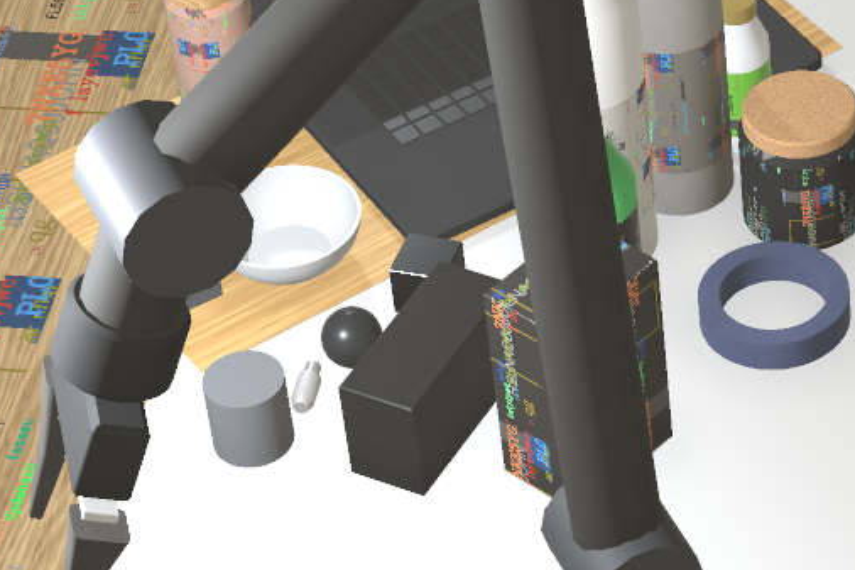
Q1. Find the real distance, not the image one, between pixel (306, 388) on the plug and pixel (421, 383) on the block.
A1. 0.13 meters

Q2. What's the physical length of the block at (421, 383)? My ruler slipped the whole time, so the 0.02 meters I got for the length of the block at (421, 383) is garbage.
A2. 0.14 meters

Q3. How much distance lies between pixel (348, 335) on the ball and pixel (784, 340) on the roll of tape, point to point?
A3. 0.3 meters

